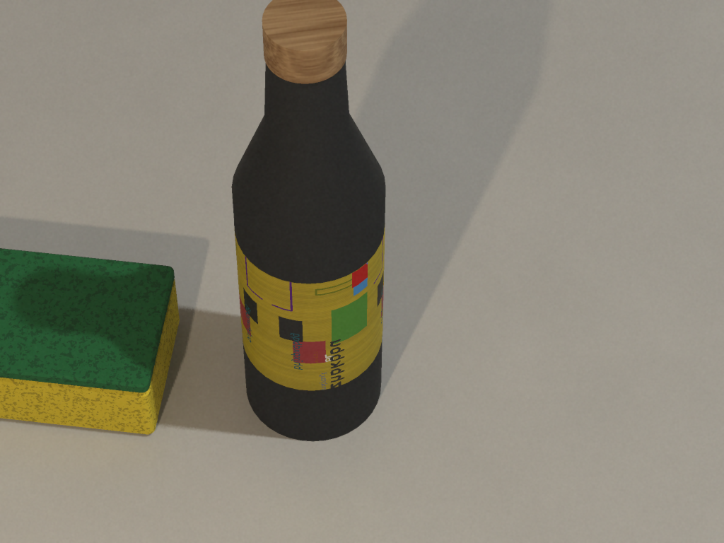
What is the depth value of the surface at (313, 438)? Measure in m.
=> Roughly 0.883 m from the viewpoint.
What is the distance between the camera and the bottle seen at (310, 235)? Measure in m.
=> About 0.772 m.
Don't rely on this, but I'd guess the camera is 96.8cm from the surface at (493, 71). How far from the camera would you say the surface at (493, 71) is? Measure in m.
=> Roughly 1.016 m.
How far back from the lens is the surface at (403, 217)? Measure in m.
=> Close to 0.96 m.
